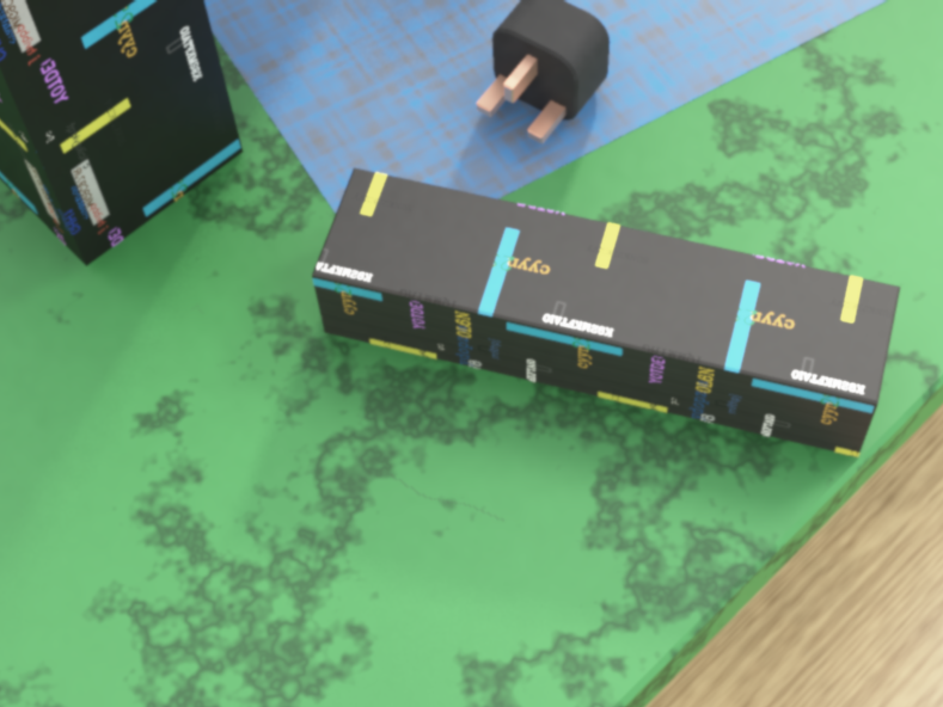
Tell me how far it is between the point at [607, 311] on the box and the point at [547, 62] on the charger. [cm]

Approximately 10.8 cm.

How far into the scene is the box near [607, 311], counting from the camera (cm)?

Approximately 53.2 cm.

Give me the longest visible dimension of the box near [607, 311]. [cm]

Approximately 18.2 cm.

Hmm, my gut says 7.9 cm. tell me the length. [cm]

Approximately 18.2 cm.

